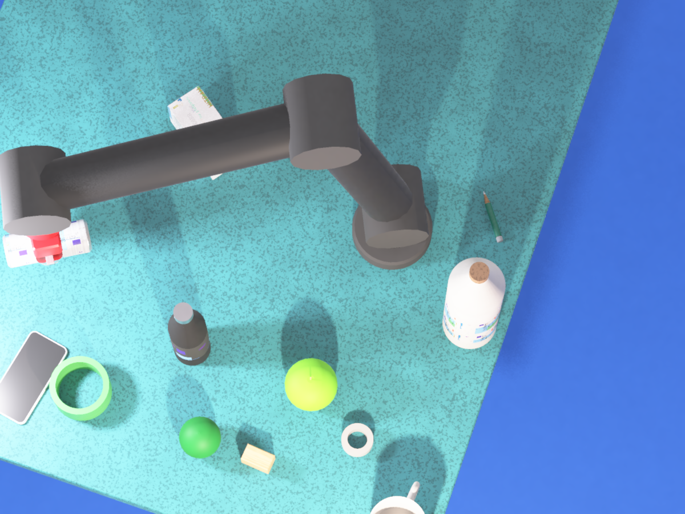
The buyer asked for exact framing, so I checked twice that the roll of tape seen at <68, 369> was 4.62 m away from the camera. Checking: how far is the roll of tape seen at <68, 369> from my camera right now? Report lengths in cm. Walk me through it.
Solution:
Depth = 462.0 cm (from the question)
Answer: 462.0 cm
